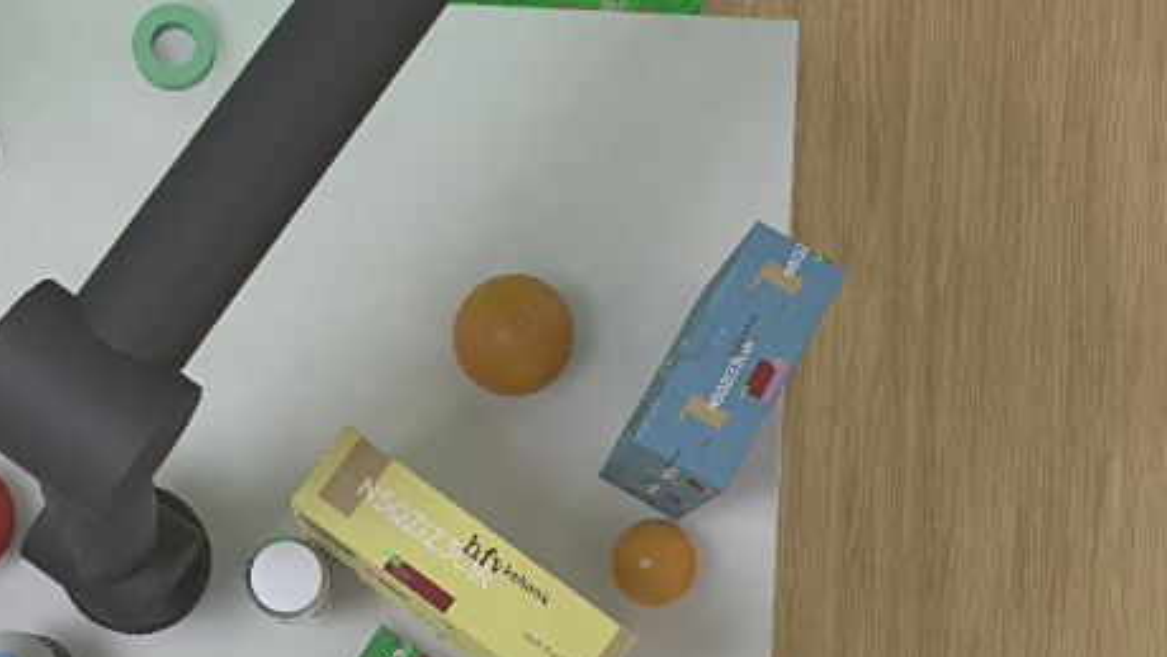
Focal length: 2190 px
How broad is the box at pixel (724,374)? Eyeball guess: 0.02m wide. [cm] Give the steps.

Distance from the camera ≈ 131.9 cm
Opposite edges: (674, 346), (773, 402)
Size in the image = √((773 − 674)² + (402 − 346)²) = 114 px
True size = distance from the camera × size in the image / focal length = 131.9 × 114 / 2190 = 6.9 cm
